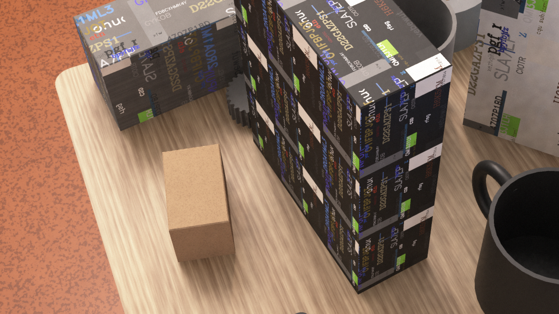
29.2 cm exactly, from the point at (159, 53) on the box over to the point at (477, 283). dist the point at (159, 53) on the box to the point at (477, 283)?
Straight line: 29.2 cm.
